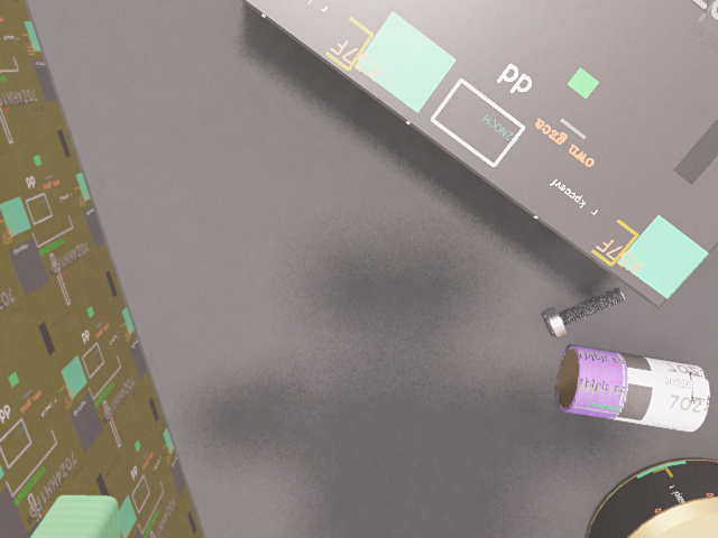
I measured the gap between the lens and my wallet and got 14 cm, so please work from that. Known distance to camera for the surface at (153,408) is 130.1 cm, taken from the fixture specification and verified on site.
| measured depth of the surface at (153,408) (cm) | 130.1 |
